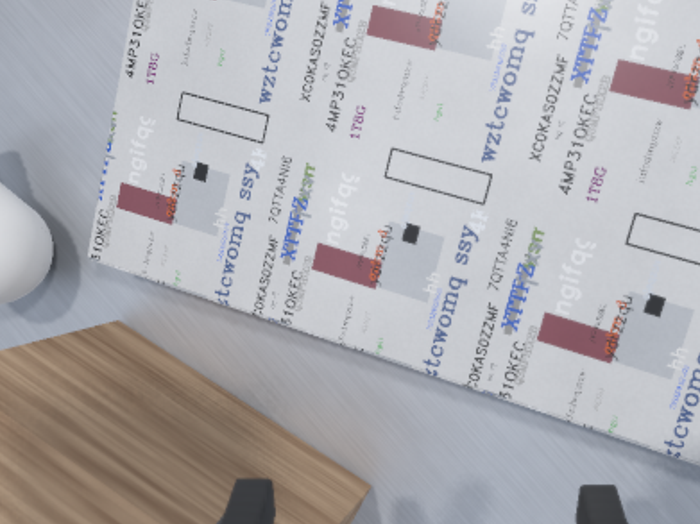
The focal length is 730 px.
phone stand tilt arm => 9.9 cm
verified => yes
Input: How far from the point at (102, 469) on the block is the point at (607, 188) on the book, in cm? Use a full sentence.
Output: In the real scene, the point at (607, 188) on the book and the point at (102, 469) on the block are separated by 11.9 cm, point to point.
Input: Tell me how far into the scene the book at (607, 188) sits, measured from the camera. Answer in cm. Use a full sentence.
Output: The distance between the lens and the book at (607, 188) is 14.8 cm.
